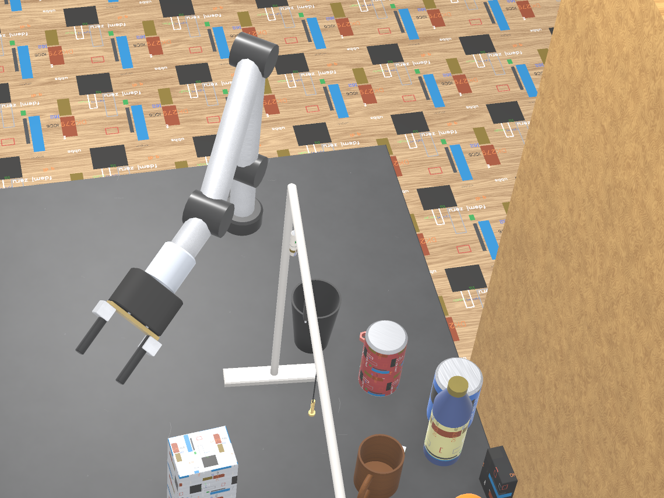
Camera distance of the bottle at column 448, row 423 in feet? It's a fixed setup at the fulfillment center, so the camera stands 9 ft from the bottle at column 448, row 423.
9 ft
